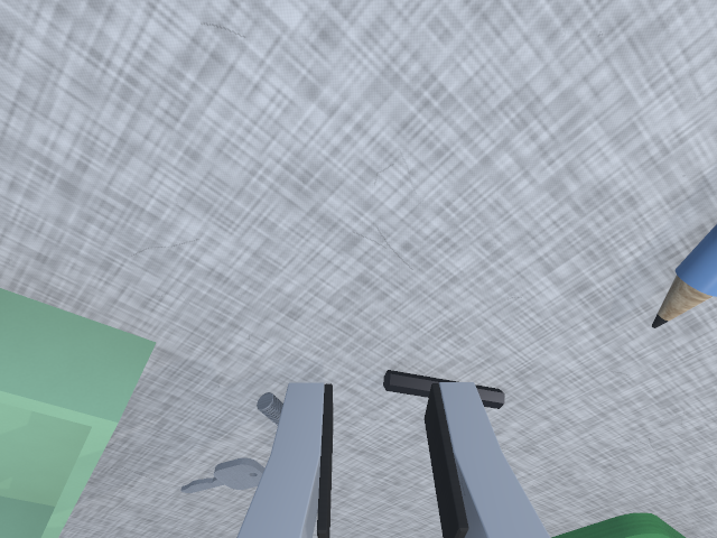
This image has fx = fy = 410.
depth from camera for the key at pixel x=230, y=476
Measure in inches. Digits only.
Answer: 8
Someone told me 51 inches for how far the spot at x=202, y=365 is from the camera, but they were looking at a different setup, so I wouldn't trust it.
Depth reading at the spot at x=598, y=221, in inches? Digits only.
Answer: 5
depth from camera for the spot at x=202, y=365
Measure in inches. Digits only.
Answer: 6
